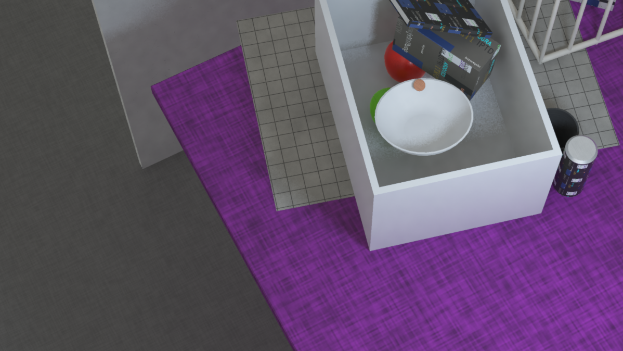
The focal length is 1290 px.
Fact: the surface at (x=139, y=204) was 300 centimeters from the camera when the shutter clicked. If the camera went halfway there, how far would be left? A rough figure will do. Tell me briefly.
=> It works out to 150 centimeters.
